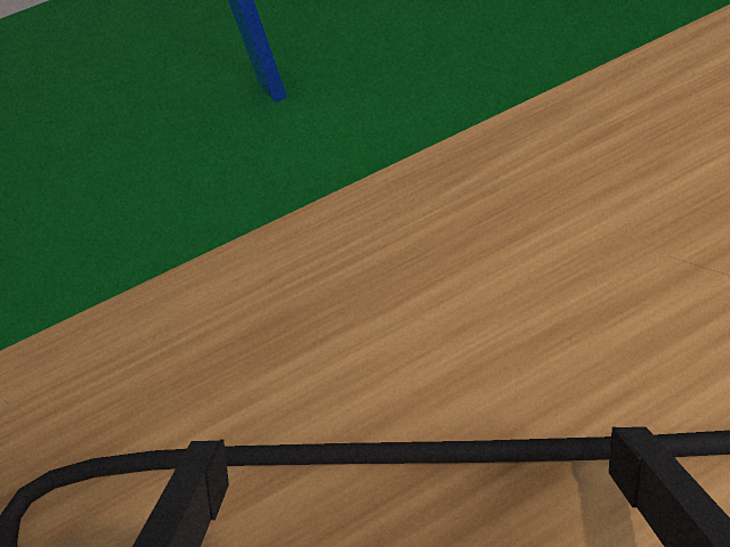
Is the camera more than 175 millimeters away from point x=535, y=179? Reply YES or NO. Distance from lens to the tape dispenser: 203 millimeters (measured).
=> YES.
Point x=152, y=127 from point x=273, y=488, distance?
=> Roughly 2132 millimeters.
